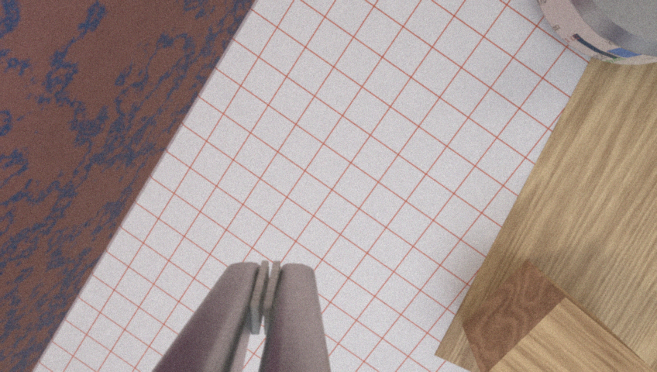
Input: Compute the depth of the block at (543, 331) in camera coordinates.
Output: 16.9 cm.
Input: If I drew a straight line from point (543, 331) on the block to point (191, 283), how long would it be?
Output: 16 cm.
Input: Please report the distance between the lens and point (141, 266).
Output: 23.1 cm.
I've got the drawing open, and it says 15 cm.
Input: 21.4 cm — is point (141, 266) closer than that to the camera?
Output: Yes.
